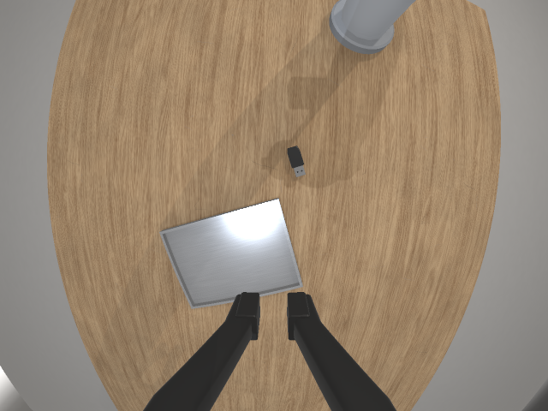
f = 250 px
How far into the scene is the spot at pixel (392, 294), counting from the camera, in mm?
333 millimetres.
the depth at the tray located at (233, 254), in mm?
322 millimetres.
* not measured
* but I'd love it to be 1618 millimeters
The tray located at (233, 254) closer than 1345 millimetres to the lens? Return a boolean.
True
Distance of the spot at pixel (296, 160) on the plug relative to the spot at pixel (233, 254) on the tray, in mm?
149 millimetres.
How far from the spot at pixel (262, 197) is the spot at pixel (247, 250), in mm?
74 millimetres.
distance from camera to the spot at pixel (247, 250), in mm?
320 millimetres.
